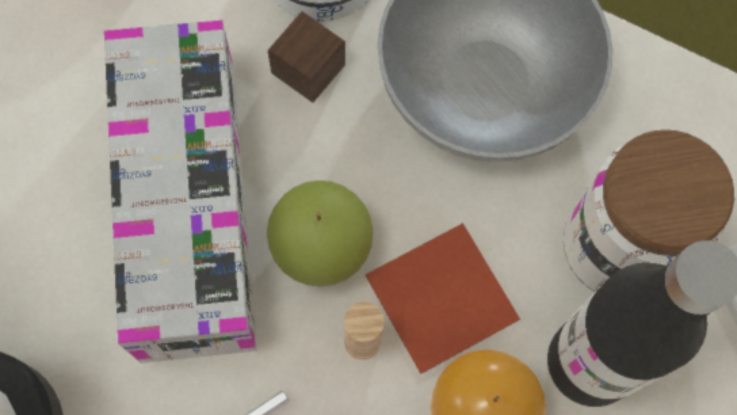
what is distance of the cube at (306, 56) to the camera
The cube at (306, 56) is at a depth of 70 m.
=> 70 m can't be right. It looks like about 70 centimeters.
